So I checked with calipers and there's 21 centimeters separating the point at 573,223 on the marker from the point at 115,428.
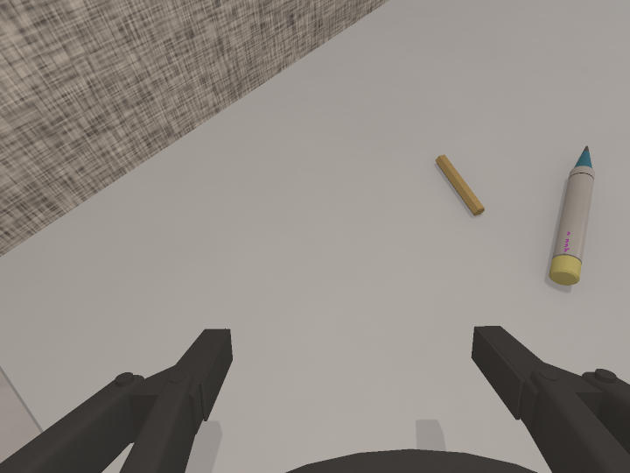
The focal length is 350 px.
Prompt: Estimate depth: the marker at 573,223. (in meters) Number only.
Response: 0.181

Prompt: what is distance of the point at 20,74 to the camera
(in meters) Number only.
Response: 0.318

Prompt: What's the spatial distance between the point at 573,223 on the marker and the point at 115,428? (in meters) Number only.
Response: 0.21

